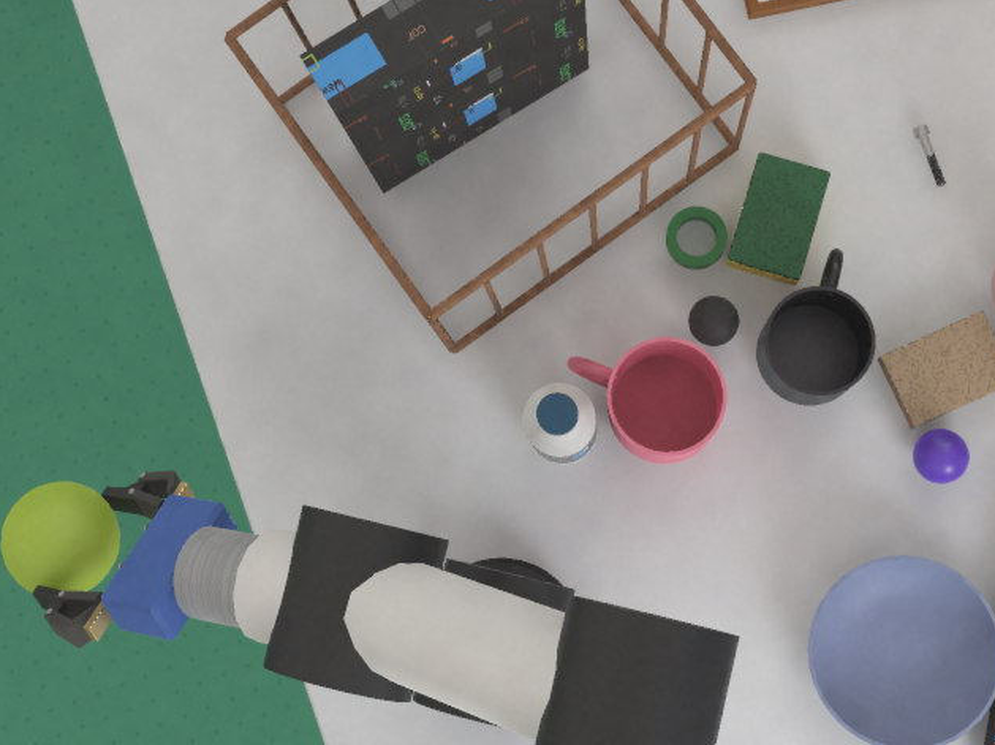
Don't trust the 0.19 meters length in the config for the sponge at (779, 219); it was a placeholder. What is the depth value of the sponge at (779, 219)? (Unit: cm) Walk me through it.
Physical size ≈ 9.4 cm
Opposite edges: (761, 276), (794, 162)
Size in pixels = √((794 - 761)² + (276 - 162)²) = 119 px
Focal length ≈ 2030 px
Distance from the camera = focal length × physical size / size in pixels = 2030 × 9.4 / 119 = 160.4 cm
